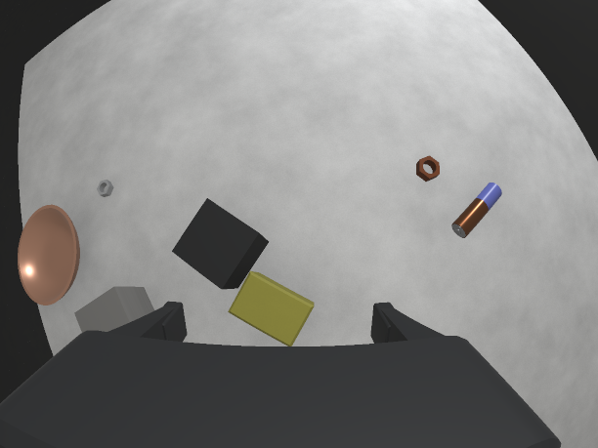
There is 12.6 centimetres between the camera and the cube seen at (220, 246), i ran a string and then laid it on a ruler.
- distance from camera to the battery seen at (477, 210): 14.2 centimetres
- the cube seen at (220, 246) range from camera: 12.6 centimetres
